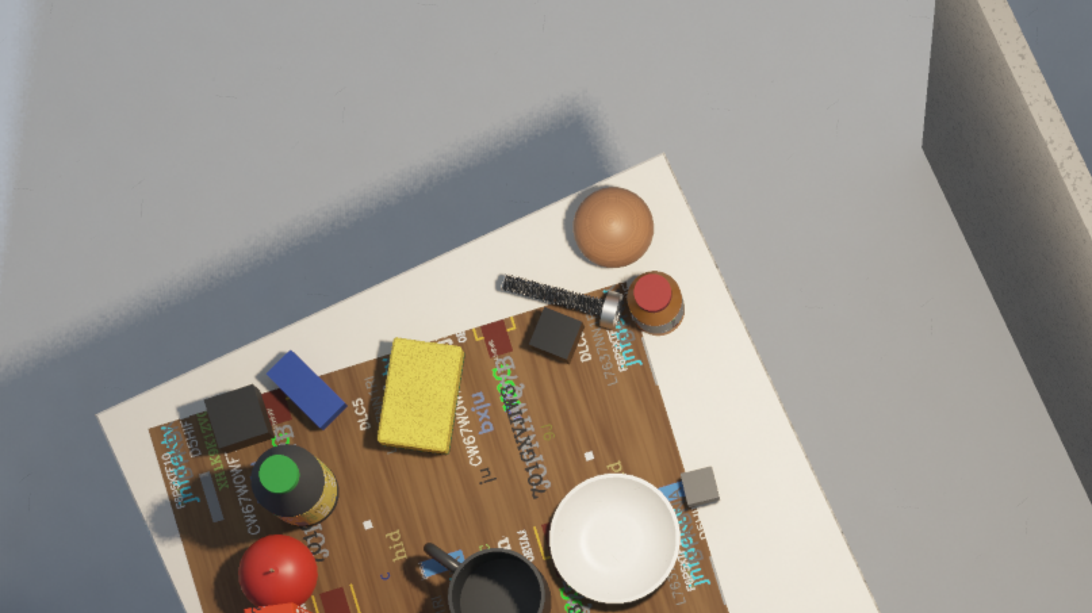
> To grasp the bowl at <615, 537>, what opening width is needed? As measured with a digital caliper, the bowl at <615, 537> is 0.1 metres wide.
0.1 metres
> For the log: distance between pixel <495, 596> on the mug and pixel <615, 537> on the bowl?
~0.1 metres
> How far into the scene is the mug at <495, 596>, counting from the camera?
~3.26 metres
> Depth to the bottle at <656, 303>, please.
~3.19 metres
